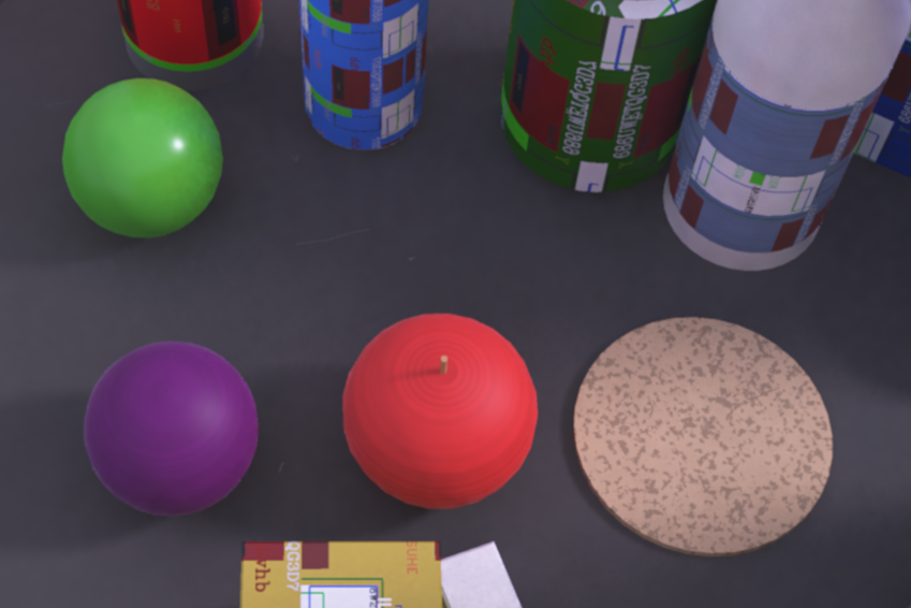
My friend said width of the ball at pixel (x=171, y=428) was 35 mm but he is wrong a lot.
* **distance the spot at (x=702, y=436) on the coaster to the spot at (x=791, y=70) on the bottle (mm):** 159
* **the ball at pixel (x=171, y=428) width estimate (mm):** 64
